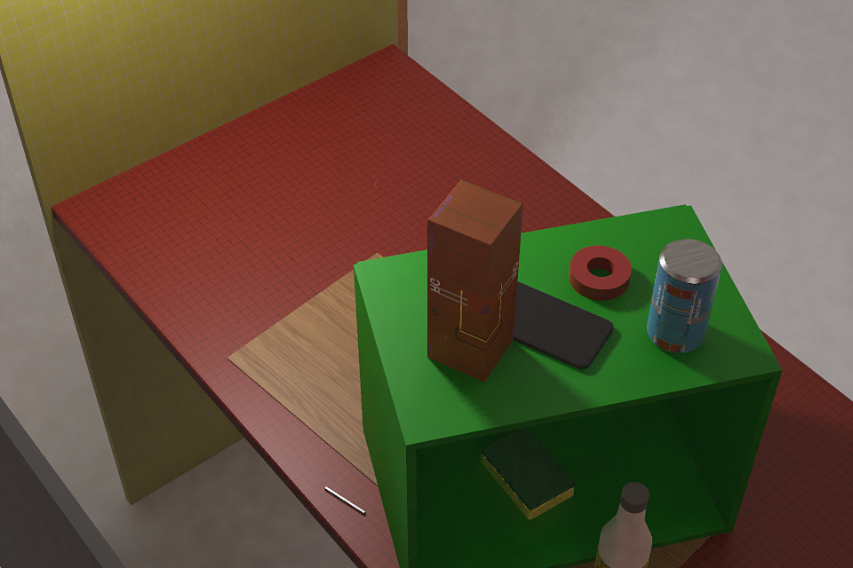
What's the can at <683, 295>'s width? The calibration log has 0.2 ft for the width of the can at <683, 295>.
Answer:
0.2 ft.
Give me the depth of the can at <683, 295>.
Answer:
~4.4 ft.
